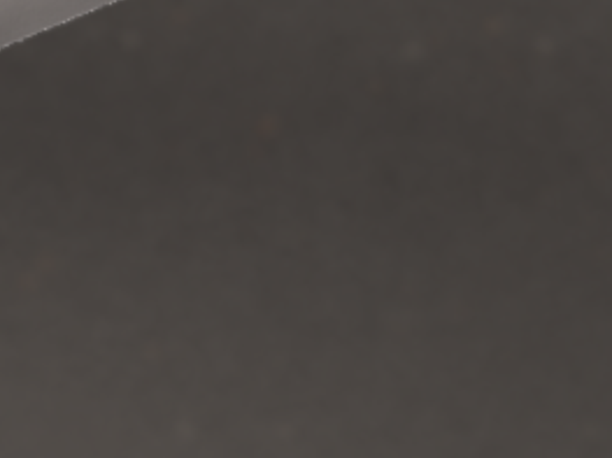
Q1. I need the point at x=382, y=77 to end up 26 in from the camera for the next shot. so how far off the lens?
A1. Close to 25.8 in.

